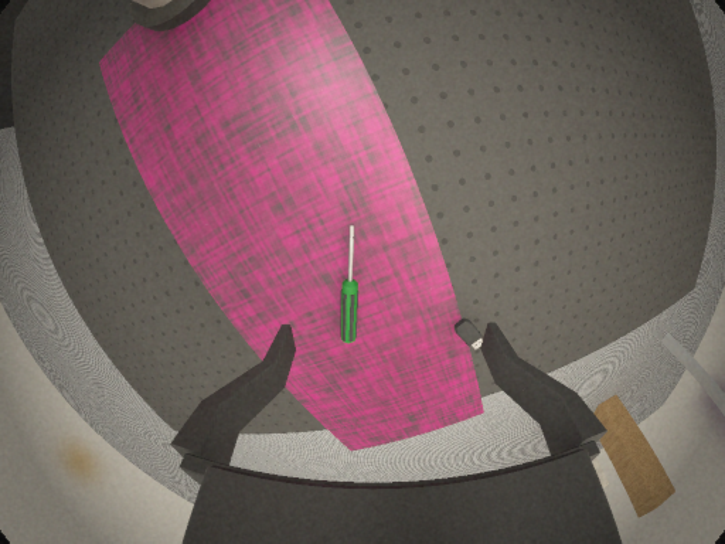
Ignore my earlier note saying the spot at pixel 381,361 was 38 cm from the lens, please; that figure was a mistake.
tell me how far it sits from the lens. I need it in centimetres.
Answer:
approximately 27.6 cm
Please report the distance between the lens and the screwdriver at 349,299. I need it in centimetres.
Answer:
approximately 22.5 cm
